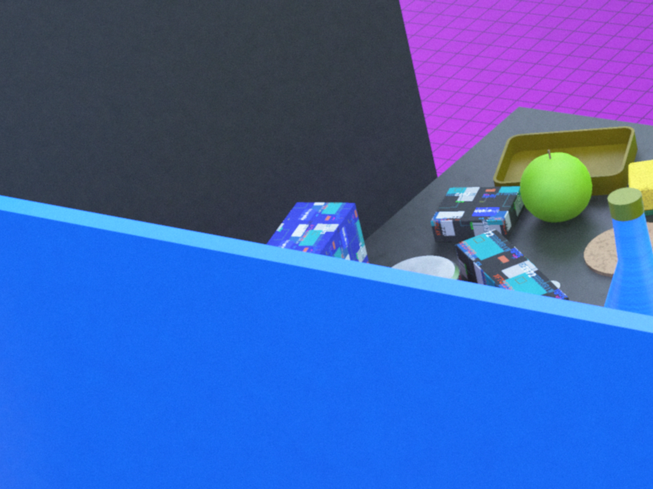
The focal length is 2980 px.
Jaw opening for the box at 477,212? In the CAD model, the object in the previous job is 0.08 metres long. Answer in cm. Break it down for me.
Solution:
Distance ≈ 322.7 cm
Edges: (434, 215), (521, 212)
Size in the image = sqrt((521 - 434)^2 + (215 - 212)^2) = 87 px
True size = distance * size in the image / focal length = 322.7 * 87 / 2980 = 9.4 cm
